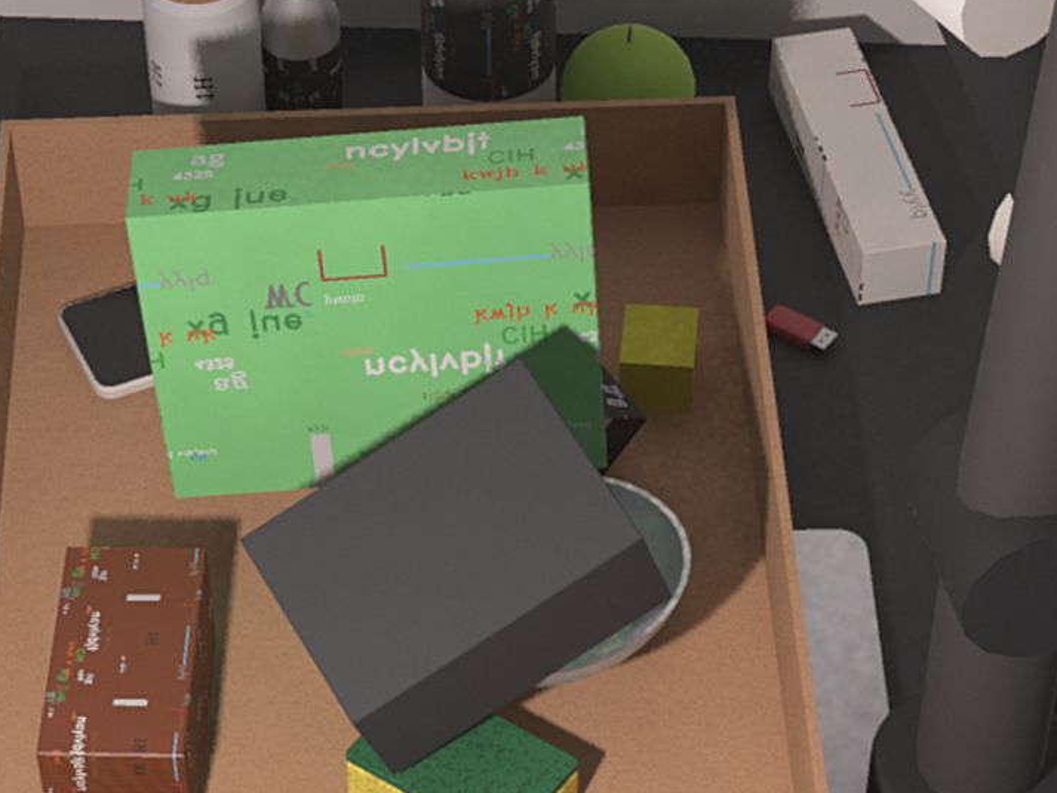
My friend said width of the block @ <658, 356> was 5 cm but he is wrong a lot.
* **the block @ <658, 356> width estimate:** 4 cm.
